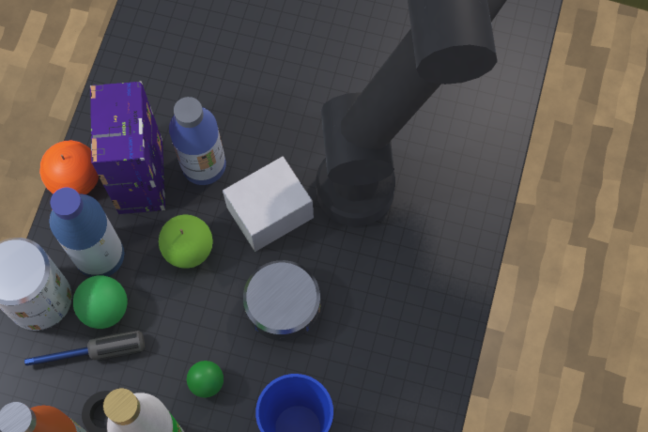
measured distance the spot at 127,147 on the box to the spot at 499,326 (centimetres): 108.7
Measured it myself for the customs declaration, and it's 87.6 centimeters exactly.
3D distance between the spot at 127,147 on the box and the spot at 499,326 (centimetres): 87.6
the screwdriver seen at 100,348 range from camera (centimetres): 98.3
